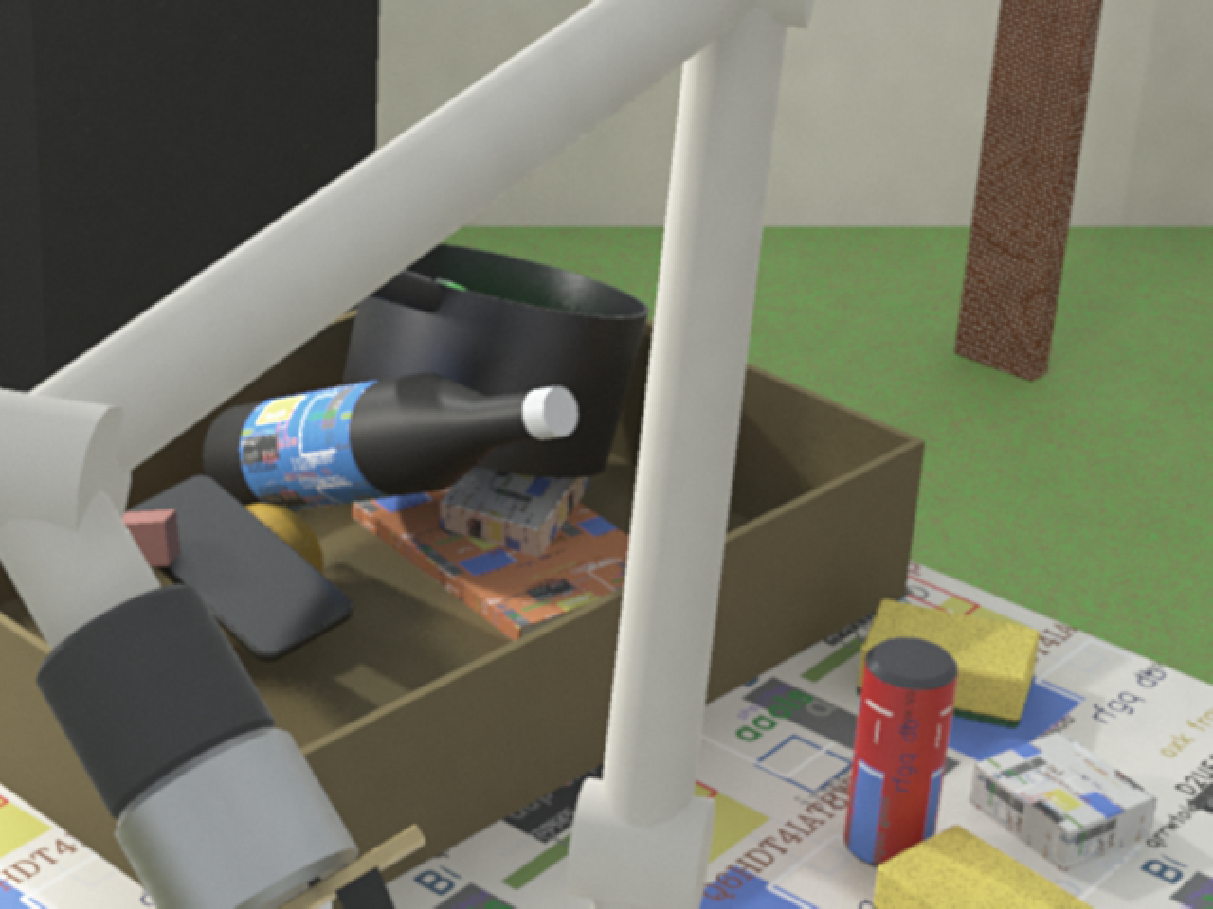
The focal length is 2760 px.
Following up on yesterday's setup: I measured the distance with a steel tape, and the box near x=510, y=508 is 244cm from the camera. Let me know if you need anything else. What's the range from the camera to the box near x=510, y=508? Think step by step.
Distance = 244.0 cm (as stated)
So the depth is 244.0 cm.
